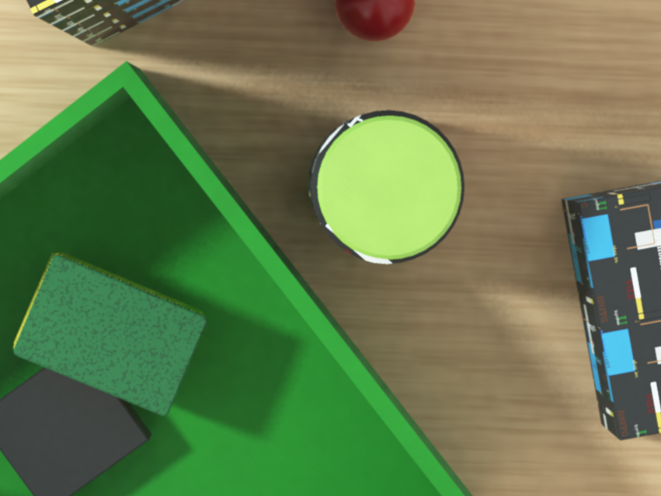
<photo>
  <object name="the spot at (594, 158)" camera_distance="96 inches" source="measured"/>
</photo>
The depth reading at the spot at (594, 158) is 96 inches.
